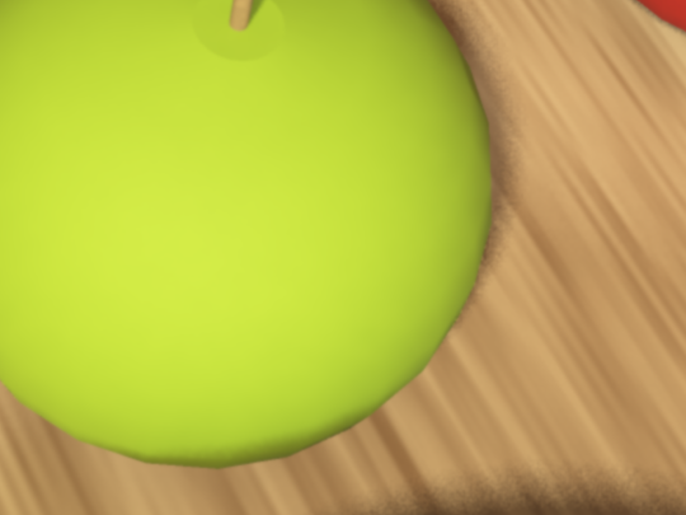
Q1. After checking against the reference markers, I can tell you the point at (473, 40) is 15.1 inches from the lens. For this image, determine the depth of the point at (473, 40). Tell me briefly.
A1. Depth: 15.1 inches.

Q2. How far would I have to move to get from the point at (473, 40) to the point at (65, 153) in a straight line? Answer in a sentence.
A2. I get 6 inches.

